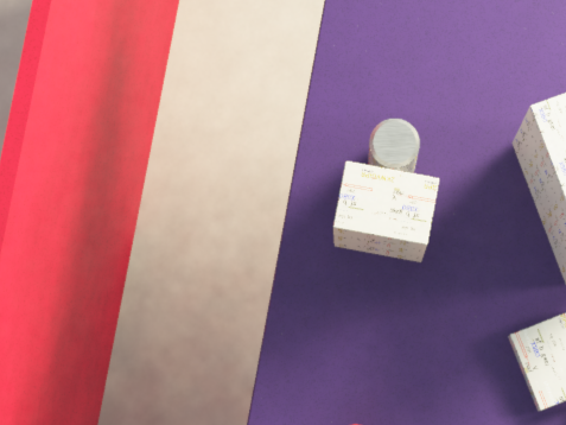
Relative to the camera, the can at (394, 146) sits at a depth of 2.01 m.
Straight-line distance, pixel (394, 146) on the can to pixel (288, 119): 1.07 m.
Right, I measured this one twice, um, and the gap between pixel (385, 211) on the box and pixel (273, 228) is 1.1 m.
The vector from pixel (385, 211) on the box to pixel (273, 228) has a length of 1.1 m.
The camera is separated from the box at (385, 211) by 2 m.
